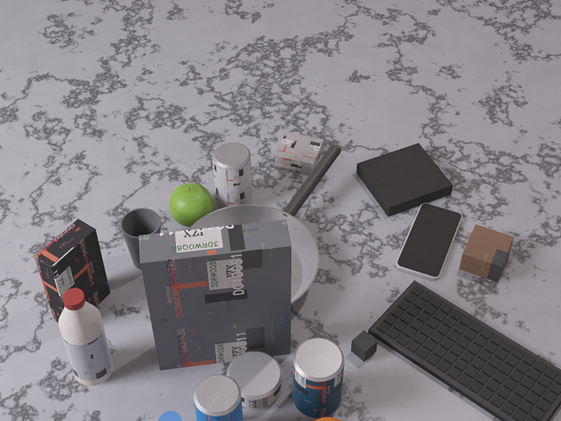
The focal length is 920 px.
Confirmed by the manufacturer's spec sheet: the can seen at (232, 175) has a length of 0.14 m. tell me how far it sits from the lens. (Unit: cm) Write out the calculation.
Physical size ≈ 14.0 cm (from the question)
Edge pixels: (230, 142), (235, 205)
Apparent size = √((235 − 230)² + (205 − 142)²) = 63 px
Depth = focal length × physical size ÷ apparent size = 920 × 14.0 ÷ 63 = 204.4 cm
